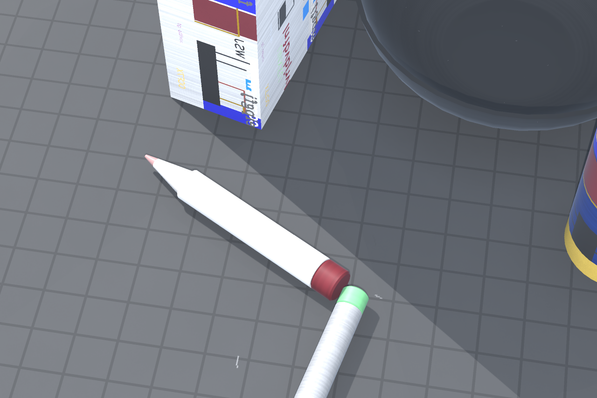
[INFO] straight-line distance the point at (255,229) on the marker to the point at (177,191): 5.3 cm
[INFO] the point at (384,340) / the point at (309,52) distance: 19.9 cm
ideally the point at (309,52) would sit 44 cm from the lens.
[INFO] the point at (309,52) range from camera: 78 cm
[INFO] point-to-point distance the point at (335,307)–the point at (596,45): 24.1 cm
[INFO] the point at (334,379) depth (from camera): 65.2 cm
